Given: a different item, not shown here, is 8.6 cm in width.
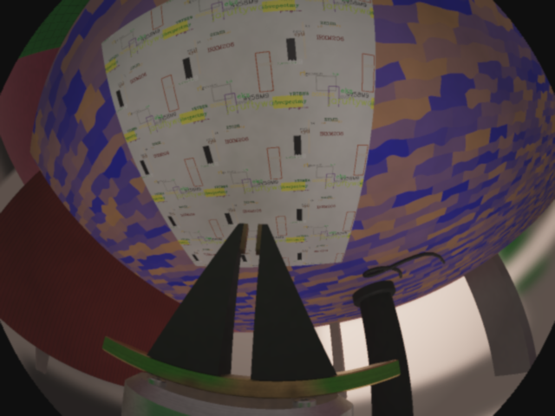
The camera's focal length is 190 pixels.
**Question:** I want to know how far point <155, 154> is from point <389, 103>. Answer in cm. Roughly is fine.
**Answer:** Somewhere around 20 cm.

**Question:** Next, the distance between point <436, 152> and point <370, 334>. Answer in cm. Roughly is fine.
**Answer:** Close to 29 cm.

